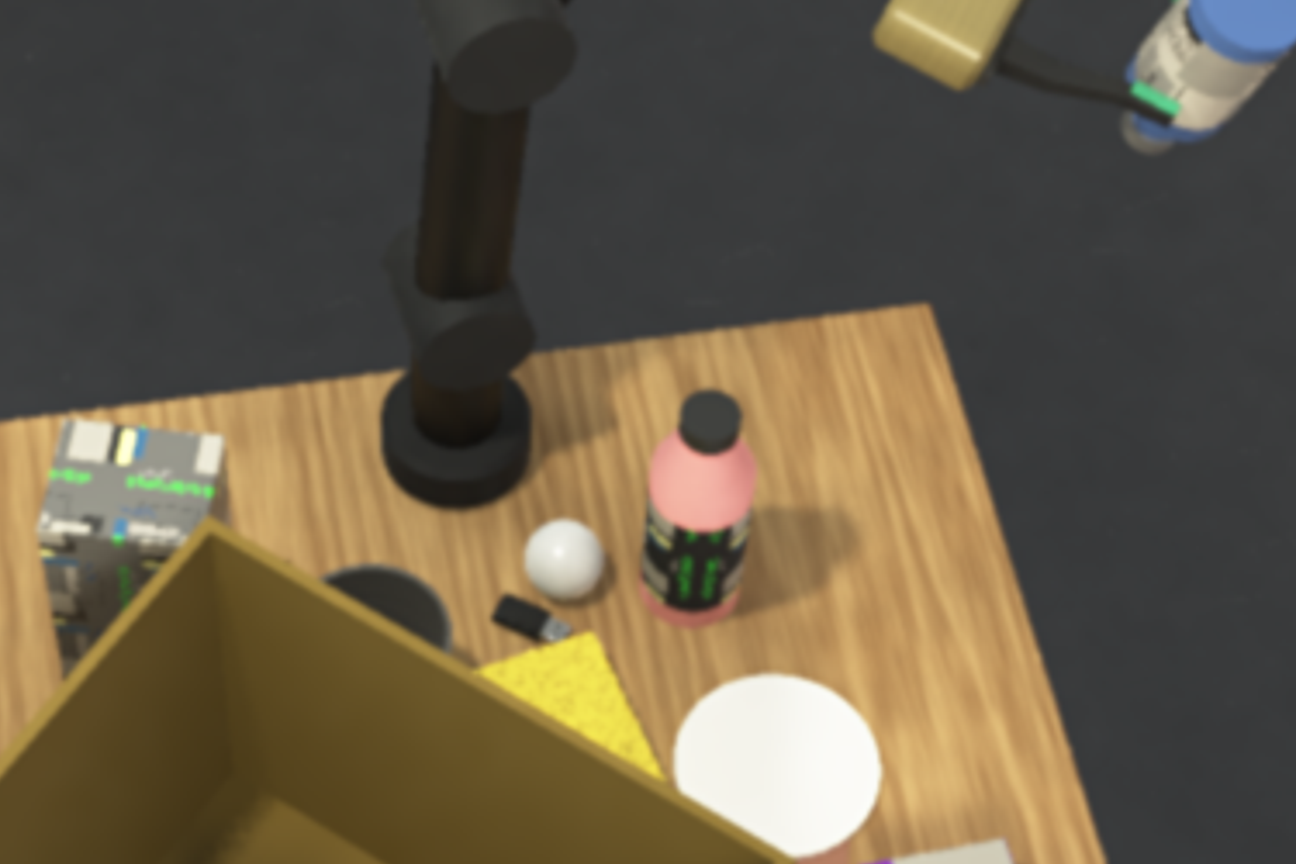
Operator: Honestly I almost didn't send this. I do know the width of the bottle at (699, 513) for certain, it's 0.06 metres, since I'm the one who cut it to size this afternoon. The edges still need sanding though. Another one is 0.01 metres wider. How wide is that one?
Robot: That comes to 0.07 metres.
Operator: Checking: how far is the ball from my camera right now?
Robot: It's 1.99 metres away.
